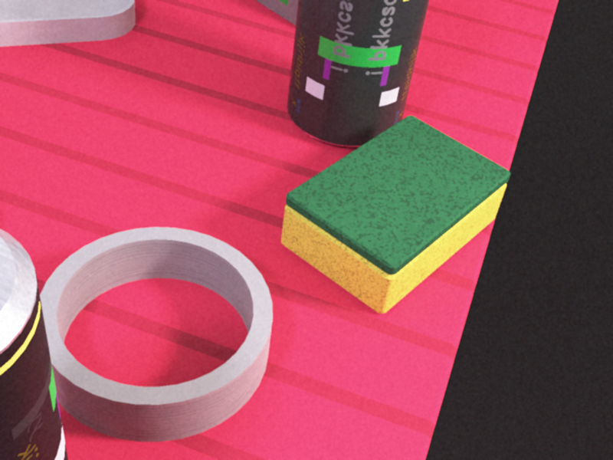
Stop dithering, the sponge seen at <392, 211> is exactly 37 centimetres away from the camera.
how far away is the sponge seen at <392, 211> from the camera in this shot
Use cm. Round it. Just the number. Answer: 37
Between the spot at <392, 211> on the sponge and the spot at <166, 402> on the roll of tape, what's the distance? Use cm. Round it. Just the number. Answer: 14
